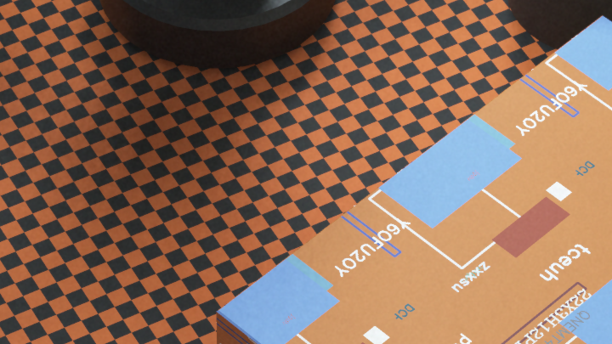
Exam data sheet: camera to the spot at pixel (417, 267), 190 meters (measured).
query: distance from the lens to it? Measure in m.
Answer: Roughly 1.6 meters. The 190 meters figure must have the wrong number or unit.
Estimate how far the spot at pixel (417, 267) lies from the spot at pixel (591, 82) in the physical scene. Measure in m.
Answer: Approximately 0.14 meters.
